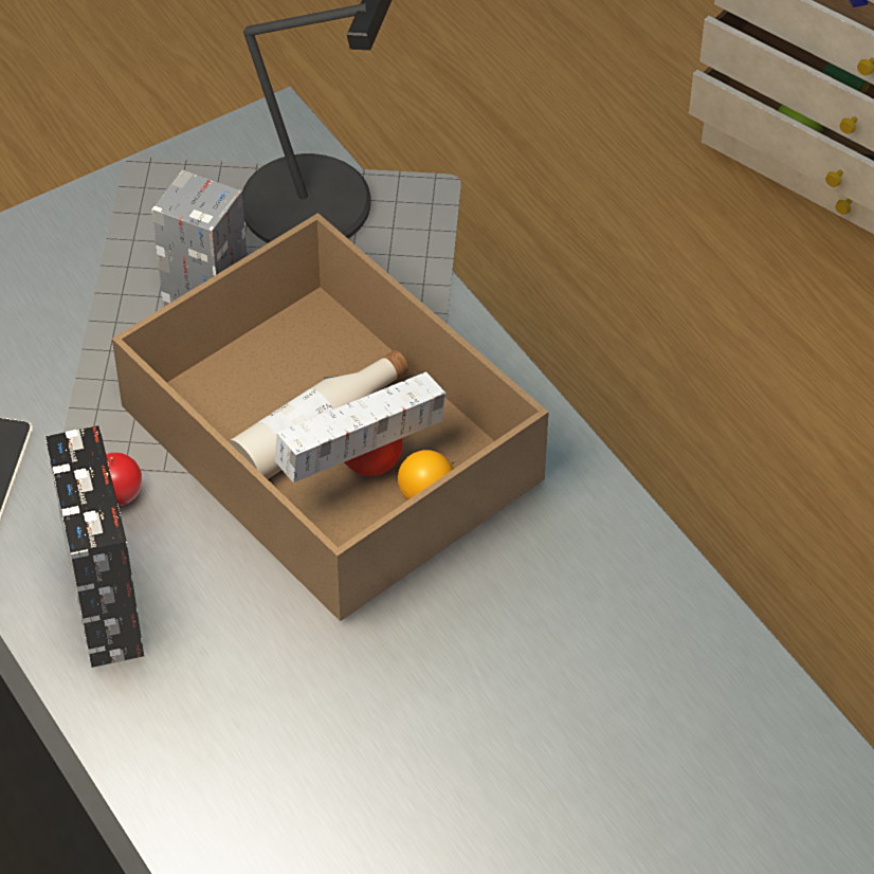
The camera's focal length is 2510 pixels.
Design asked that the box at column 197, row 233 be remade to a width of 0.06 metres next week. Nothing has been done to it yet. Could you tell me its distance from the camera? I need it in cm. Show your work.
Physical span ≈ 10.3 cm
Edges: (156, 240), (244, 230)
Span in pixels = √((244 - 156)² + (240 - 230)²) = 89 px
Distance = focal length · physical span / span in pixels = 2510 · 10.3 / 89 = 290.5 cm
